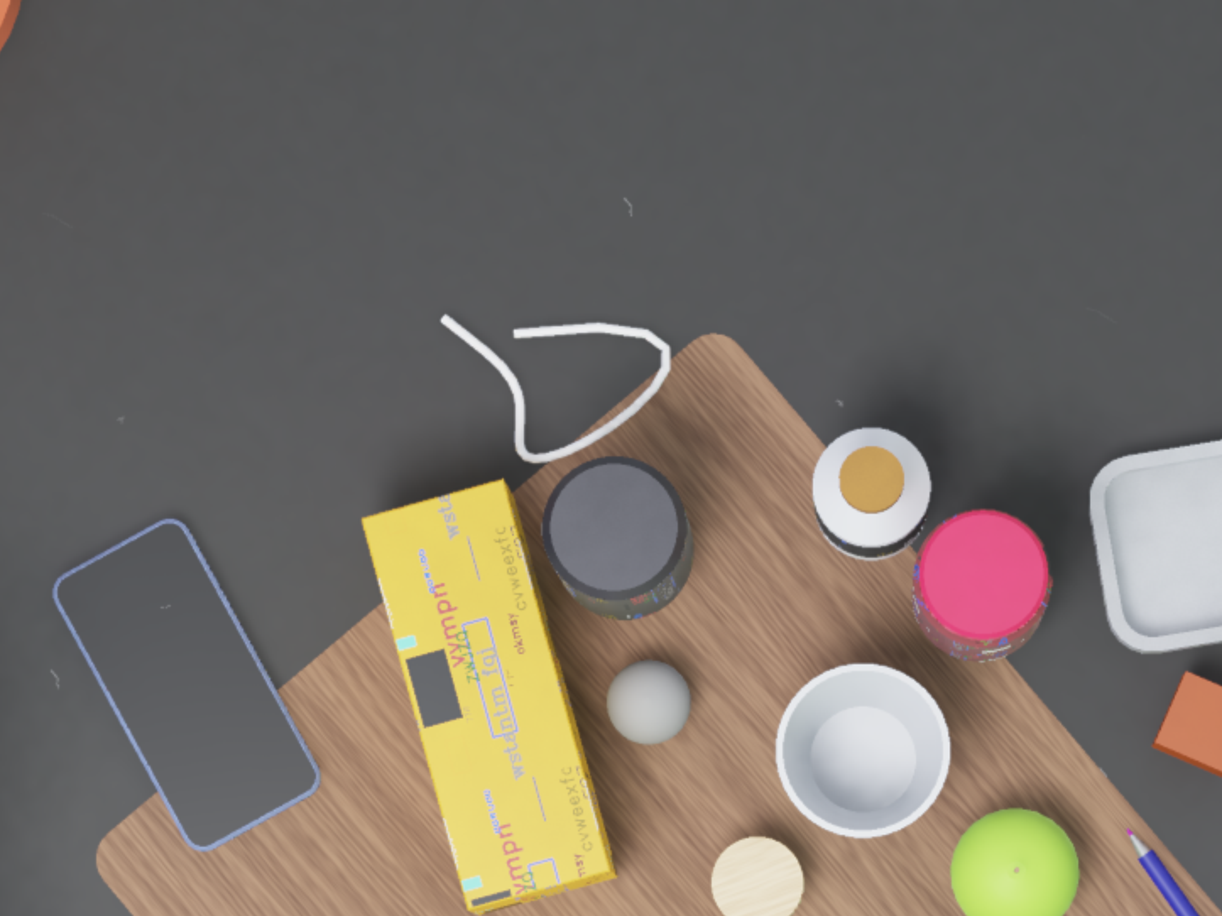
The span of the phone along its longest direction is 15 centimeters.
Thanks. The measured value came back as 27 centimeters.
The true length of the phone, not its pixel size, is 27 centimeters.
